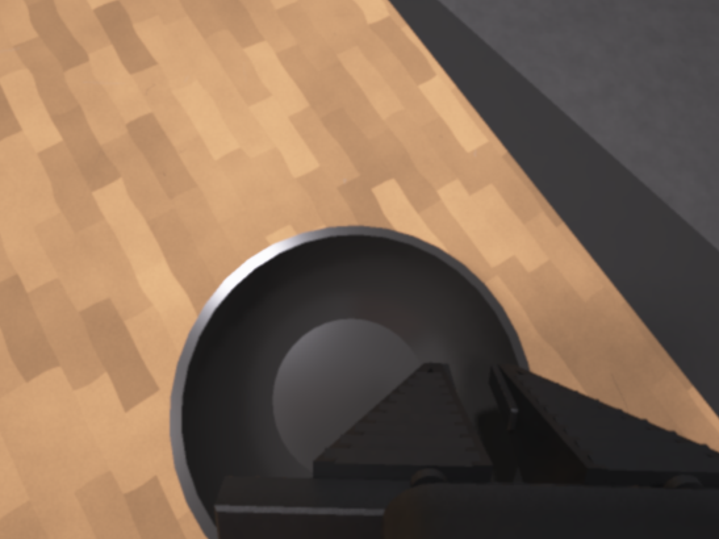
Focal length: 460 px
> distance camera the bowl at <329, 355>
0.161 m
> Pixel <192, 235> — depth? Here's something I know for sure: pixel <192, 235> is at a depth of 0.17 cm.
That 0.17 cm doesn't fit this picture. I'd estimate 0.172 m.
